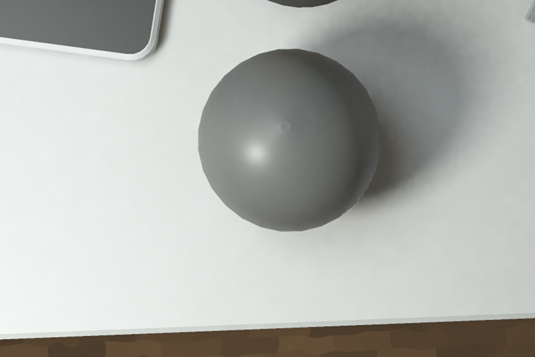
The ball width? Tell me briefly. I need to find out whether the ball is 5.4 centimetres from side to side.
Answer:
Approximately 6.5 centimetres.
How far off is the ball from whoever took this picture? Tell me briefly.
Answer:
The depth is 44.5 centimetres.
